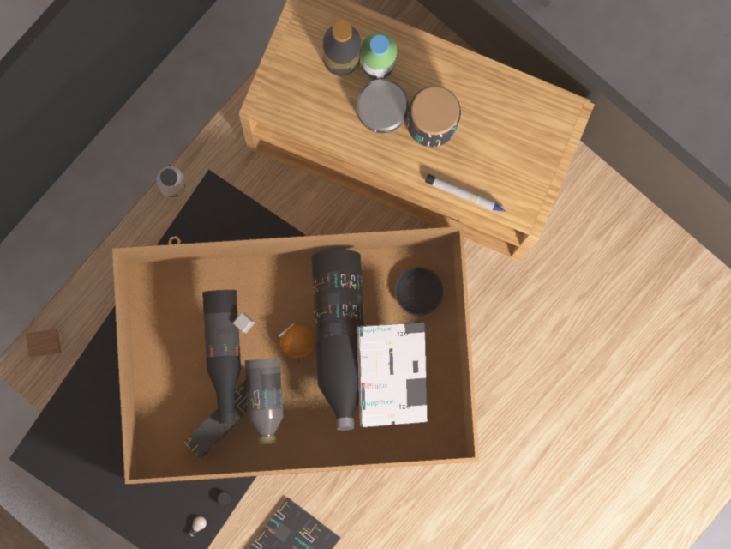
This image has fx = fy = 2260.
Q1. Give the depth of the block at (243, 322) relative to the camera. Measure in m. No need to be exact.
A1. 3.9 metres

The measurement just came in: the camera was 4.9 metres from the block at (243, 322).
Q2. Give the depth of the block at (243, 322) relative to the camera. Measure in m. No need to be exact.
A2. 4.9 metres

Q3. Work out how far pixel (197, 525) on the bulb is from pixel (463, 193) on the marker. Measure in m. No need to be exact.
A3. 1 metre

